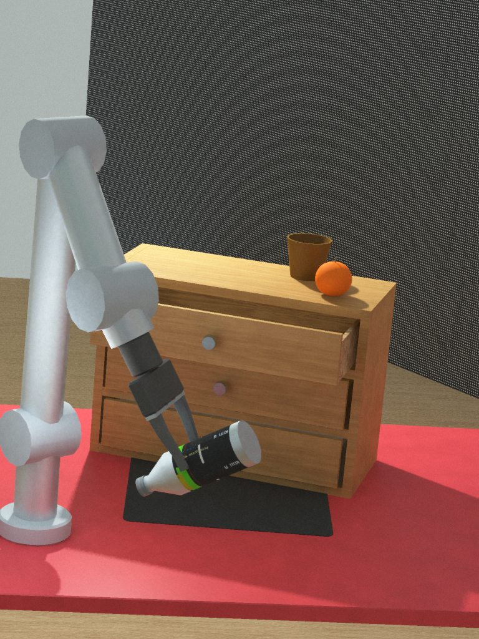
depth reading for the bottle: 2.7 meters.
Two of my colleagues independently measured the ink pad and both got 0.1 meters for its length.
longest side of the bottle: 0.2 meters.
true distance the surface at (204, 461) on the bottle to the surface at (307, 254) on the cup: 0.8 meters.
